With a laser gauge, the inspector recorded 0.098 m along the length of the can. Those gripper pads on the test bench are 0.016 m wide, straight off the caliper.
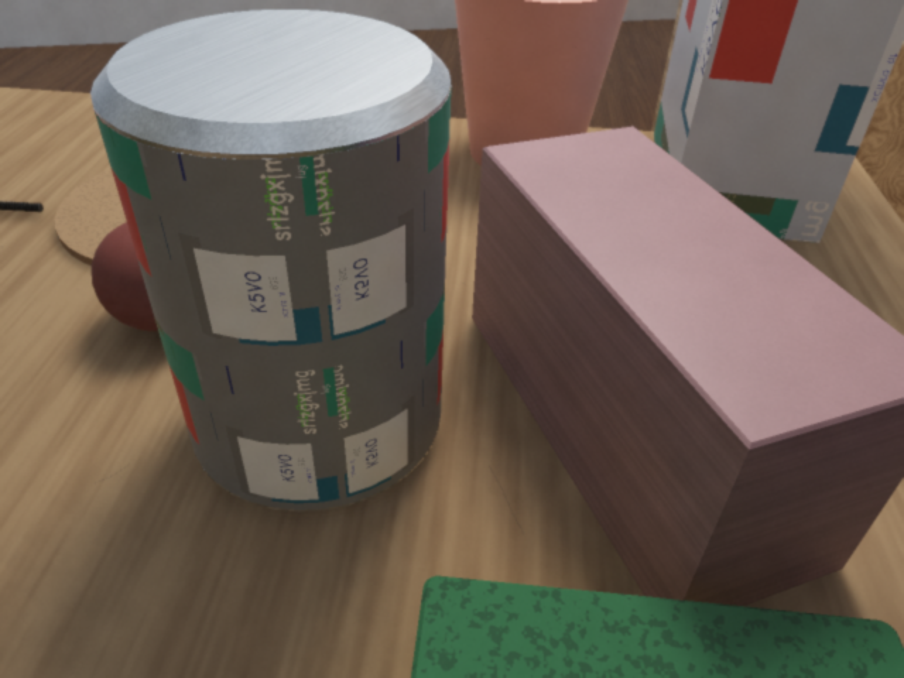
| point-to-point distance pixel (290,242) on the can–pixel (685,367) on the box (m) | 0.065 |
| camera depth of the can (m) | 0.111 |
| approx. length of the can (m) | 0.098 |
